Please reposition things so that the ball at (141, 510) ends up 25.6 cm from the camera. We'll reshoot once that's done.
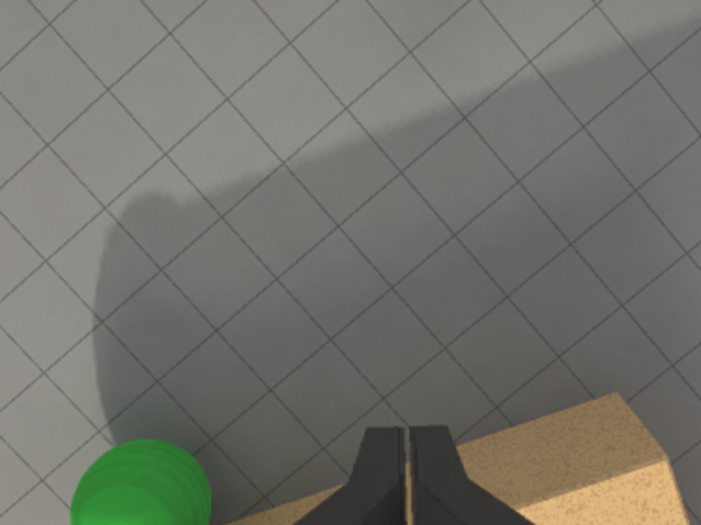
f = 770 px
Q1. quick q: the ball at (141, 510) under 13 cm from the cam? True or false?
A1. False

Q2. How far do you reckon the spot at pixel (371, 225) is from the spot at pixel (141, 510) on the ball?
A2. 9 cm

